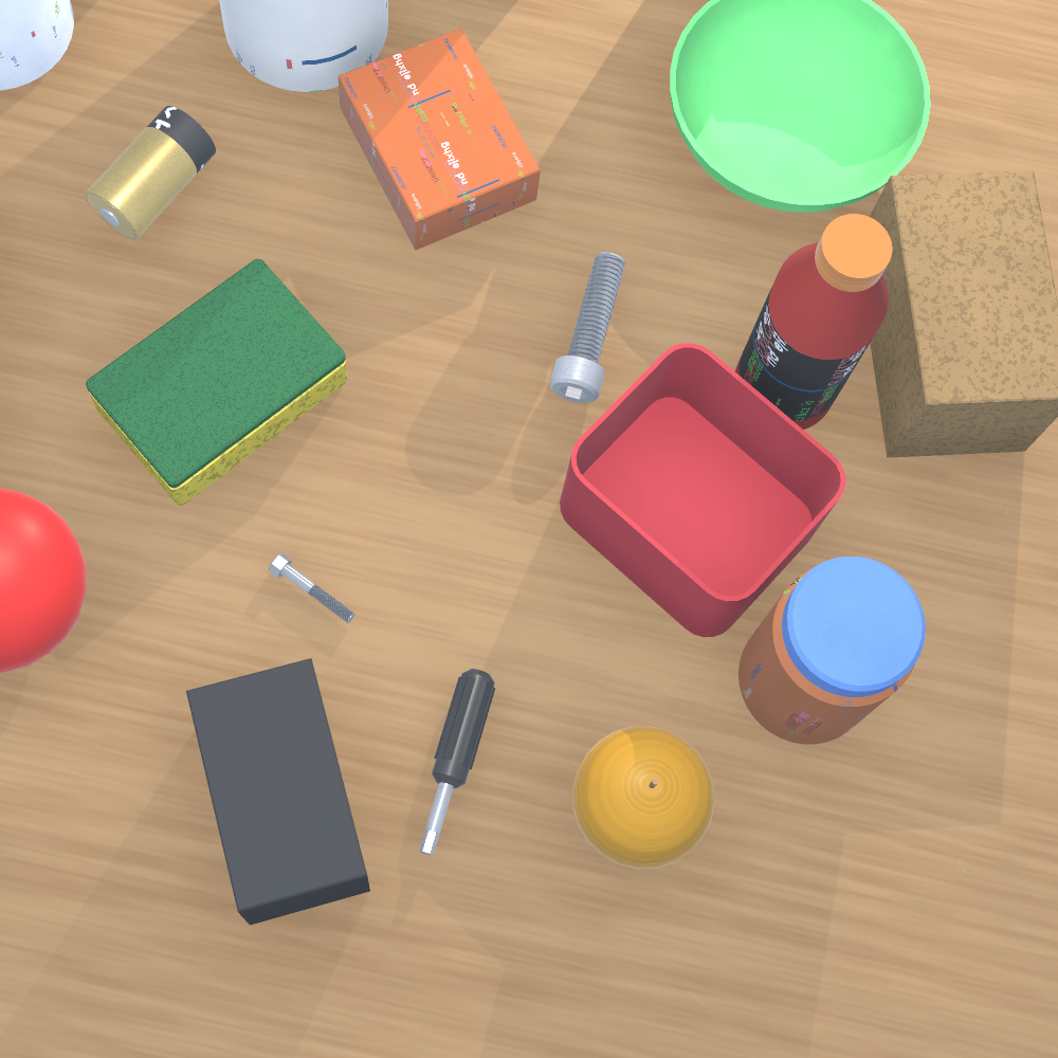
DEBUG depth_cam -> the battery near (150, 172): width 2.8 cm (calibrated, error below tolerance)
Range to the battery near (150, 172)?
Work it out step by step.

Actual span ≈ 2.8 cm (as stated)
Endpoints: (126, 149), (176, 195)
Span in the image = √((176 - 126)² + (195 - 149)²) = 68 px
Focal length ≈ 1740 px
Depth = focal length · actual span / span in the image = 1740 · 2.8 / 68 = 71.6 cm
